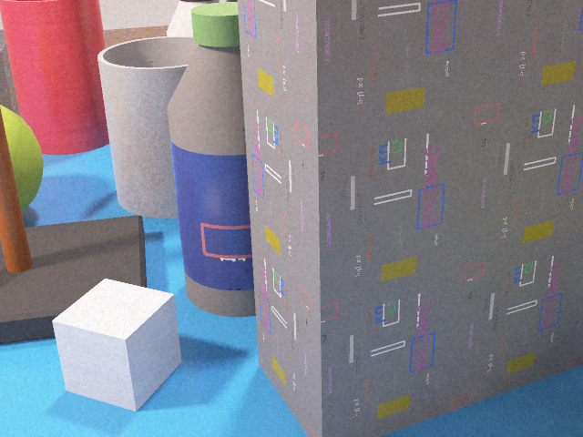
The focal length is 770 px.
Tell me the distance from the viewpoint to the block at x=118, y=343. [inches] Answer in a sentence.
The camera sees the block at x=118, y=343 at a depth of 11.8 in.

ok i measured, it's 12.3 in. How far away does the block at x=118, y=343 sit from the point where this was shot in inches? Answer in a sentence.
Along the camera's viewing axis, the block at x=118, y=343 is 12.3 in out.

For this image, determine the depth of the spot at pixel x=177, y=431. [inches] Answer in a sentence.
The spot at pixel x=177, y=431 is at a depth of 12.4 in.

